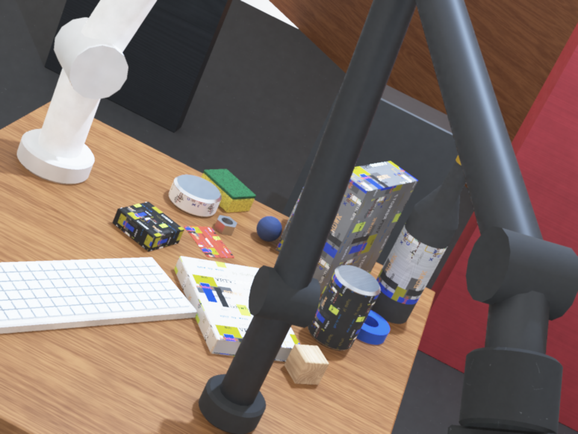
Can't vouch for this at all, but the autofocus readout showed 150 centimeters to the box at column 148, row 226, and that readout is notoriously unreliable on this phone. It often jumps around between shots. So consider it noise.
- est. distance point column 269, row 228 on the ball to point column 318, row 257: 53.4 centimeters
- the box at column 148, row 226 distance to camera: 169.3 centimeters
